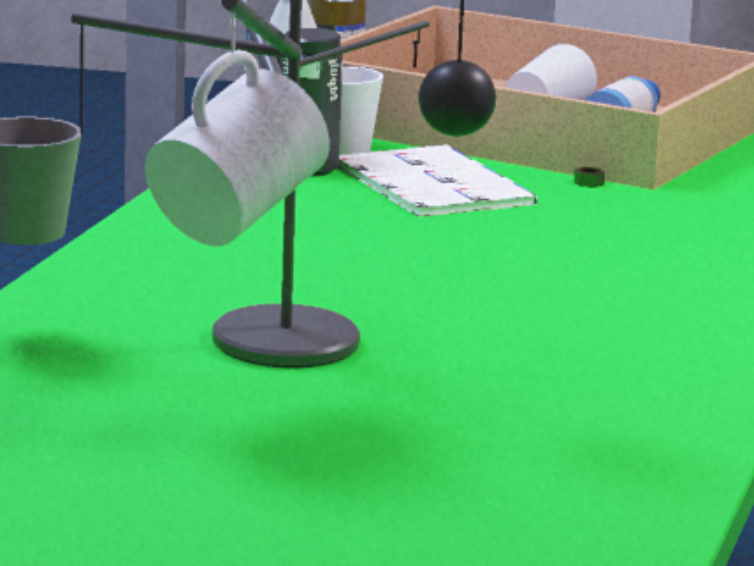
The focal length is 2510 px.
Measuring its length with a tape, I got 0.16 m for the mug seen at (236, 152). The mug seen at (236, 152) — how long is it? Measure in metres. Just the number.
0.16
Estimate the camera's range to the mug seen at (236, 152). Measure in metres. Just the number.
2.1
